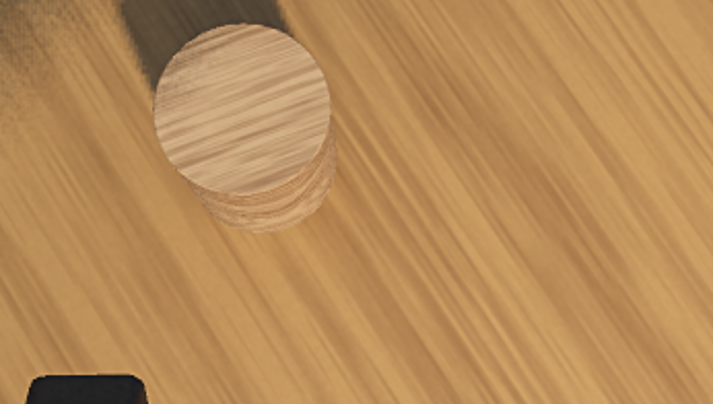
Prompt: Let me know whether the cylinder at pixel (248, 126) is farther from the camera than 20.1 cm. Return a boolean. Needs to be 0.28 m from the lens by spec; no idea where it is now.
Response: true

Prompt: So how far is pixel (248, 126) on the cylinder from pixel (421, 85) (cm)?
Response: 7.3 cm

